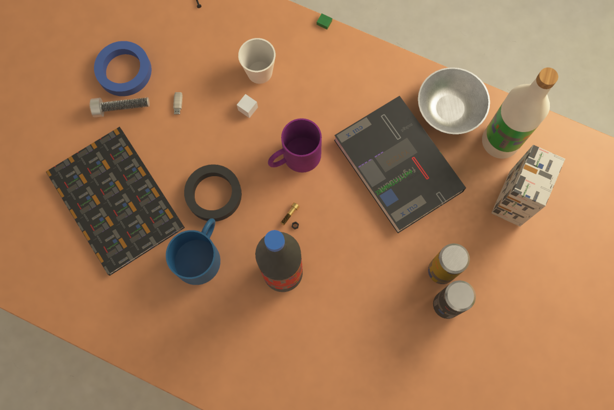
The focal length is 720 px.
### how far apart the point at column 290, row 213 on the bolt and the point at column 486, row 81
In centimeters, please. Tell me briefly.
It's about 120.7 centimeters.

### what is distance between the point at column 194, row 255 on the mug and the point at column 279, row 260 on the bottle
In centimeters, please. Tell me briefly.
I'd say 28.9 centimeters.

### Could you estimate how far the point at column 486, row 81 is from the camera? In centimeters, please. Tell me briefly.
Its depth is about 233.1 centimeters.

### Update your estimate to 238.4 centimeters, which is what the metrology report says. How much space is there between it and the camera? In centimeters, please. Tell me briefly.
No need to estimate: it's 238.4 centimeters.

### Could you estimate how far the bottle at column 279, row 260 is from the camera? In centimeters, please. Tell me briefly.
116.6 centimeters.

